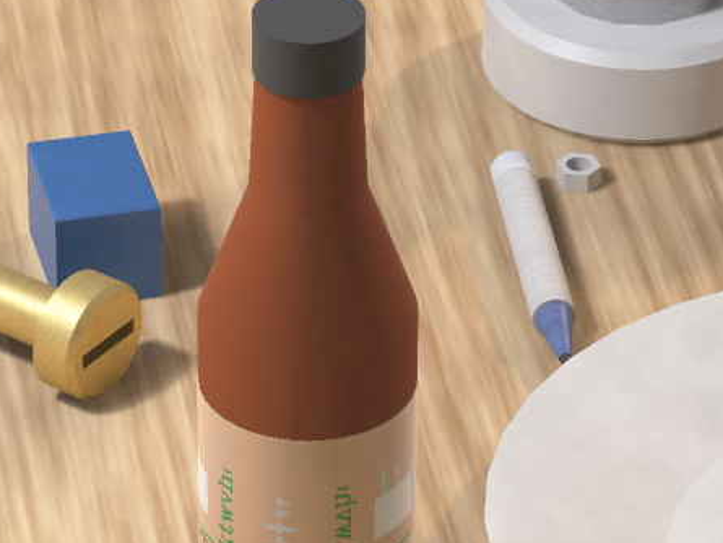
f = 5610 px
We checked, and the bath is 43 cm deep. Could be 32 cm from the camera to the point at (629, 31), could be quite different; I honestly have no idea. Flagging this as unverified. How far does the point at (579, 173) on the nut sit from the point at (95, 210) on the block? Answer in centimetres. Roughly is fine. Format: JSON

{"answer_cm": 17}

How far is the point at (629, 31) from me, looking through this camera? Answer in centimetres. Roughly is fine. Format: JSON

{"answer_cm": 184}

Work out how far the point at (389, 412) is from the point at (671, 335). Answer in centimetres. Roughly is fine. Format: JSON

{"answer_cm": 23}

